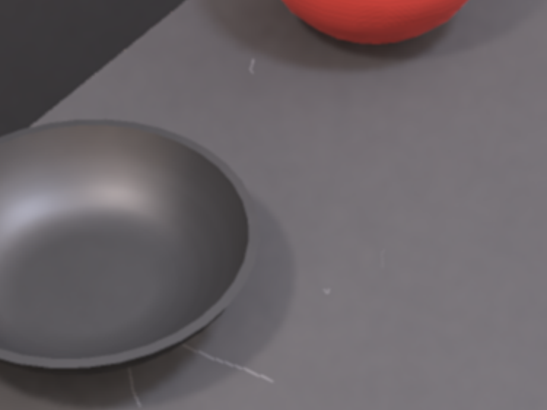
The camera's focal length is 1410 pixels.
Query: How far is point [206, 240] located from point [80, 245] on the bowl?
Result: The distance from point [80, 245] on the bowl to point [206, 240] is 3.9 cm.
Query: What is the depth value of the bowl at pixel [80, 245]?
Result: The camera depth at the bowl at pixel [80, 245] is 42.5 cm.
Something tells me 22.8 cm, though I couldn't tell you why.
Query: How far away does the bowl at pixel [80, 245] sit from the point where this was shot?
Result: The depth of the bowl at pixel [80, 245] is 42.5 cm.
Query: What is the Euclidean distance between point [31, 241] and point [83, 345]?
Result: Taking depth into account, point [31, 241] and point [83, 345] are 4.6 cm apart.
